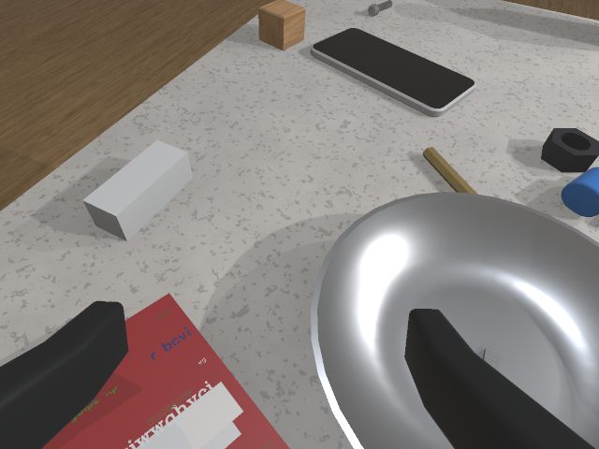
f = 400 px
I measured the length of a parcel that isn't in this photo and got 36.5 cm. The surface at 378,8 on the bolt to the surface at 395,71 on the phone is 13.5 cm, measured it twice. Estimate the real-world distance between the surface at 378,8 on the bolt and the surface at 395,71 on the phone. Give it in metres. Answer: 0.135 m.
